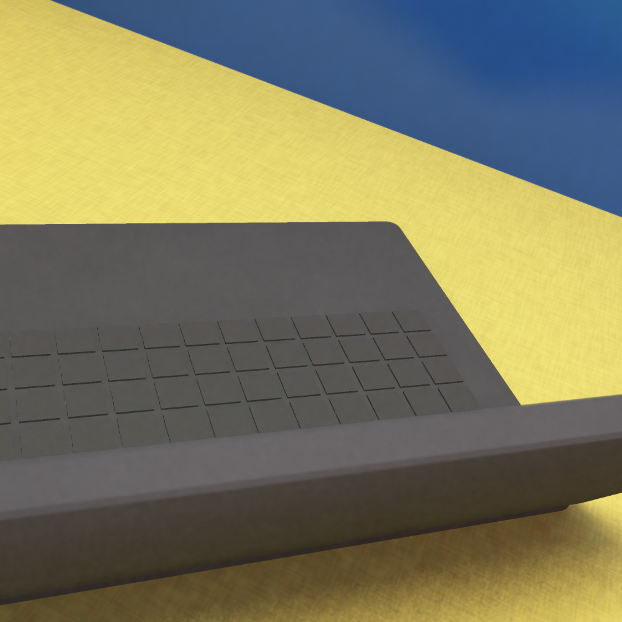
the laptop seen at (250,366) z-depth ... 38.7 cm
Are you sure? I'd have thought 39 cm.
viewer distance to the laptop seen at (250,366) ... 38.7 cm
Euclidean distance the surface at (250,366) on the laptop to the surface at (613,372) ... 21 cm
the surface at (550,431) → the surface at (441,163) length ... 49.2 cm
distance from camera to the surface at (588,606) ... 34 cm
